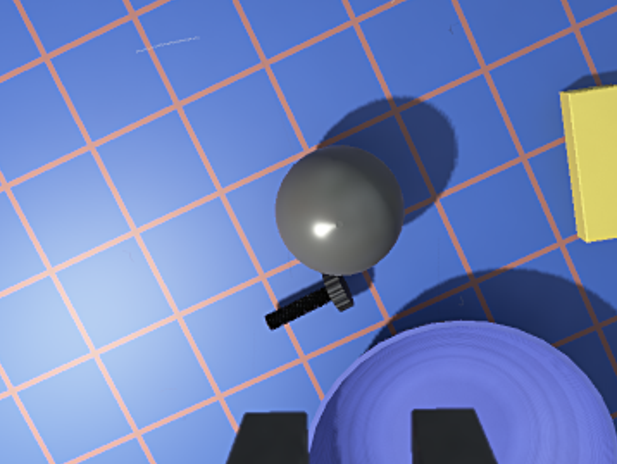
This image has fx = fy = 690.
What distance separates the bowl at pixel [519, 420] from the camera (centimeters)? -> 41 centimetres.
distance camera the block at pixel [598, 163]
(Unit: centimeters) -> It's about 36 centimetres away.
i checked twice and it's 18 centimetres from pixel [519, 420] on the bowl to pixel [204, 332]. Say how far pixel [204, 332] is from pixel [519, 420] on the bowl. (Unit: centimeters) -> Based on your figure, 18 centimetres.
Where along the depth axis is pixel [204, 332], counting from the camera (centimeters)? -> 39.1 centimetres from the camera.
